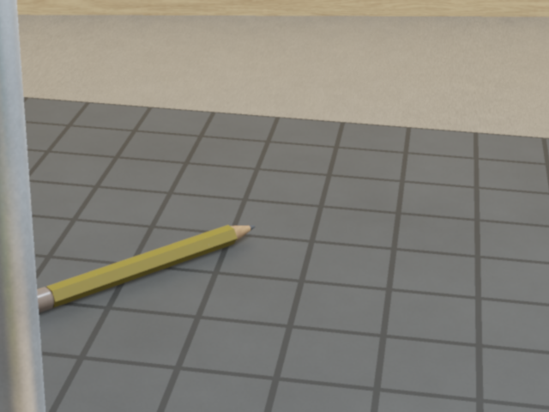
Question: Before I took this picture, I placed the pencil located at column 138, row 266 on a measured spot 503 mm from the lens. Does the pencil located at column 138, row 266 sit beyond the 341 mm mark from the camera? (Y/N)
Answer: Y

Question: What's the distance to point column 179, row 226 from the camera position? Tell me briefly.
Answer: Point column 179, row 226 sits 553 mm from the camera.

